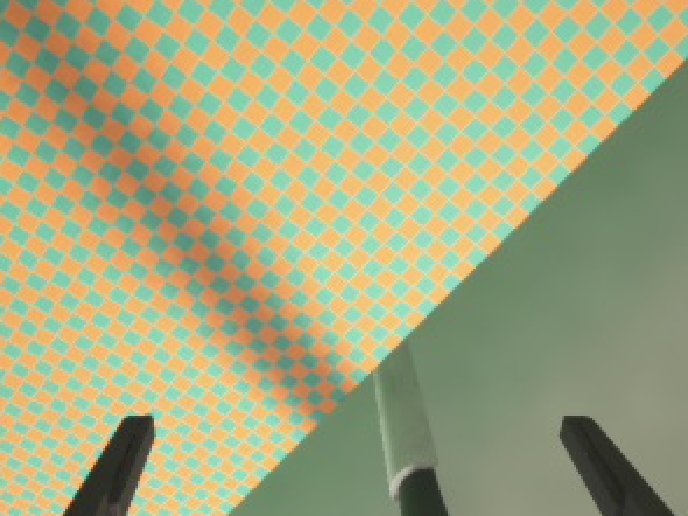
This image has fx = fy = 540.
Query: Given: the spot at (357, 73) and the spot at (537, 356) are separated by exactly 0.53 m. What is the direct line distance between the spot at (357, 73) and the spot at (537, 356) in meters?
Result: Using the given value, 0.53 m.
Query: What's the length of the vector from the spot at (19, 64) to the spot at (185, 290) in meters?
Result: 0.365 m
